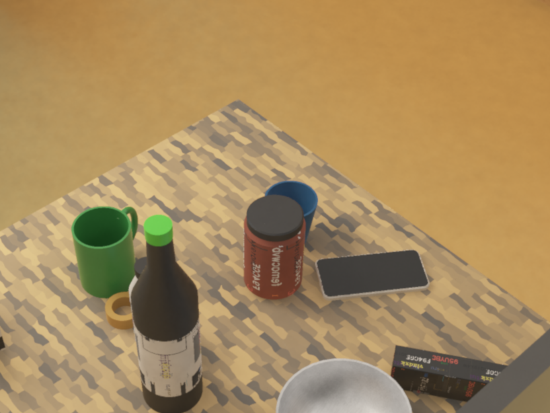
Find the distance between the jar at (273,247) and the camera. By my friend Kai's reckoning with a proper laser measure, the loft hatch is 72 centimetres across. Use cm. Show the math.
True span ≈ 8.0 cm
Edge pixels: (243, 246), (304, 248)
Span in the image = sqrt((304 - 243)^2 + (248 - 246)^2) = 61 px
Focal length ≈ 980 px
Distance from the camera = focal length * true span / span in the image = 980 * 8.0 / 61 = 128.5 cm
